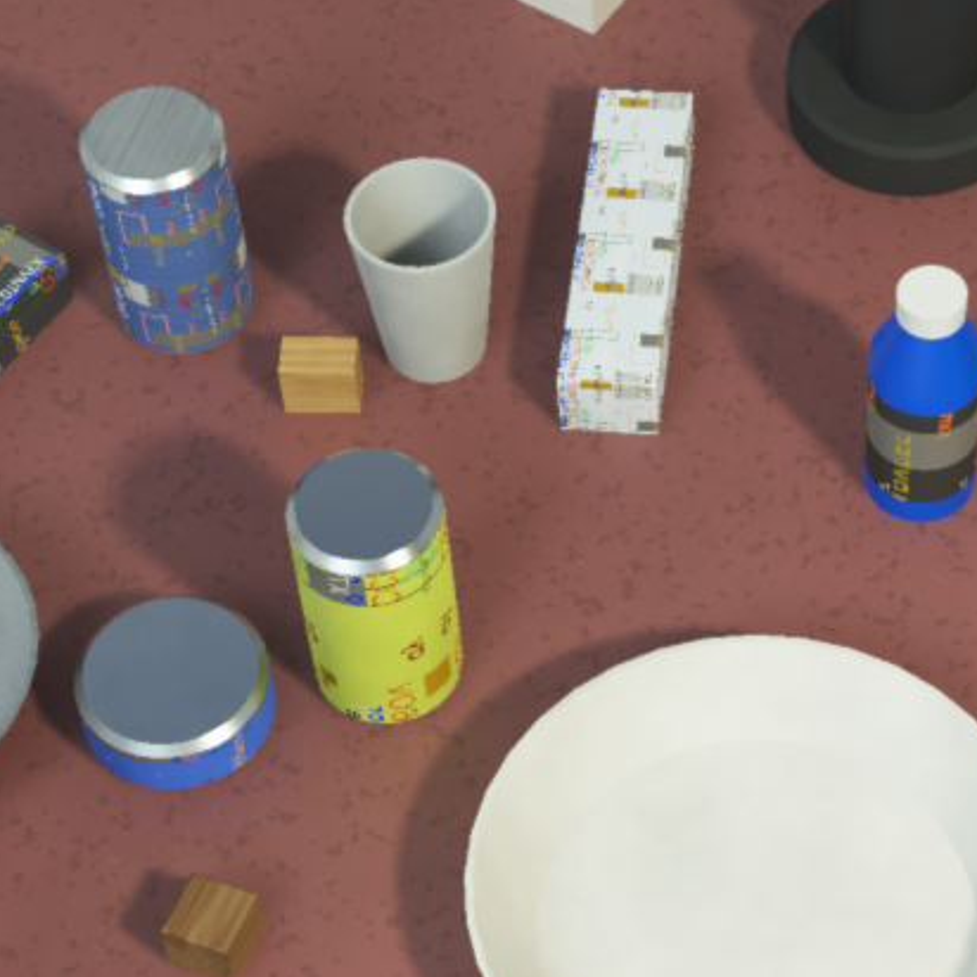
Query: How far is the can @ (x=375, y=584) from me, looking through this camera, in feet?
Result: 4.5 feet
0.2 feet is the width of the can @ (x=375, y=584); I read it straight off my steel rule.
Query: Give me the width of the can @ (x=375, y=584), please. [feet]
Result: 0.2 feet
